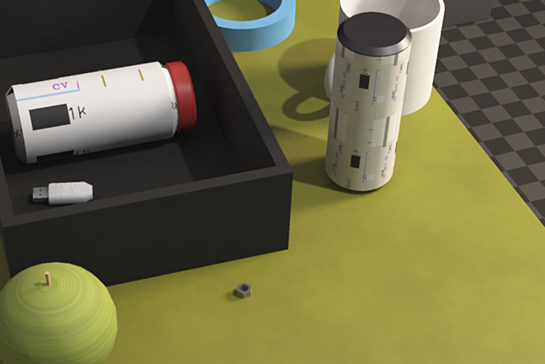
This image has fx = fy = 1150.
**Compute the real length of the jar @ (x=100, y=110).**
It's 14.3 centimetres long.

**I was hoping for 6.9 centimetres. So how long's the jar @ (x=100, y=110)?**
Maybe 14.3 centimetres.

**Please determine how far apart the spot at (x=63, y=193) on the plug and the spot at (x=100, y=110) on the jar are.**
I'd say 7 centimetres.

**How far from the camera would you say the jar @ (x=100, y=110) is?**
The depth is 87.2 centimetres.

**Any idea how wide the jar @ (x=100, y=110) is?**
I'd say 6 centimetres.

